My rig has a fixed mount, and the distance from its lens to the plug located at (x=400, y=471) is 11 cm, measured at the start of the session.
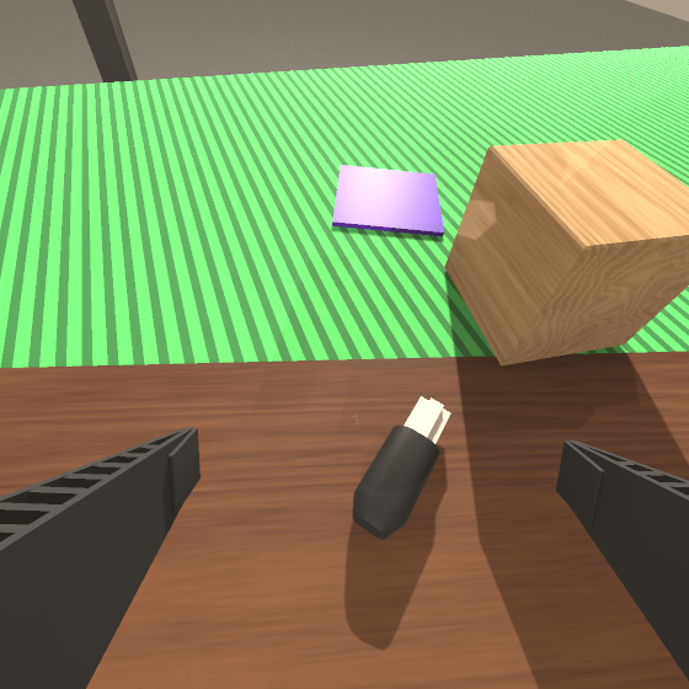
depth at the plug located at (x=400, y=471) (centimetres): 11
